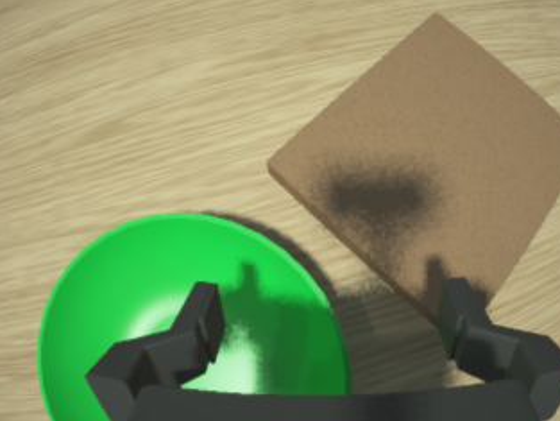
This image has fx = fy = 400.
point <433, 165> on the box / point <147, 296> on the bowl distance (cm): 19.2
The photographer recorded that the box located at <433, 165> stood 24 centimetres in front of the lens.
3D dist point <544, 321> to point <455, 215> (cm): 10.7
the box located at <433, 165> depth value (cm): 24
